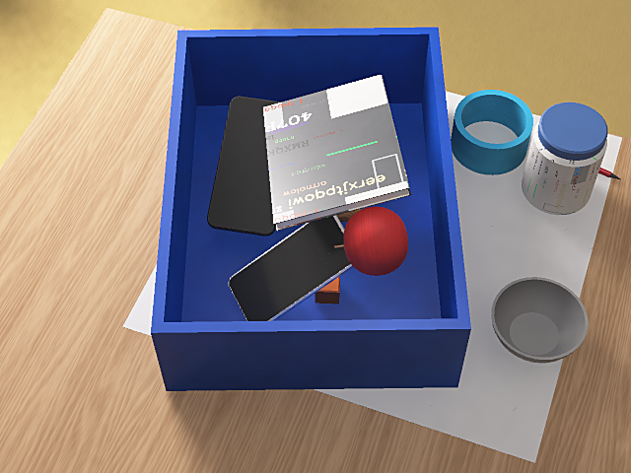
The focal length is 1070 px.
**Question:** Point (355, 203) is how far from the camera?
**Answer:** about 104.7 centimeters

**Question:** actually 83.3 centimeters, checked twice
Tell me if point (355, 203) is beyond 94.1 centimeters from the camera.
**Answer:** no

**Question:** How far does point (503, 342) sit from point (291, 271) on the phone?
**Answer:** about 18.3 centimeters

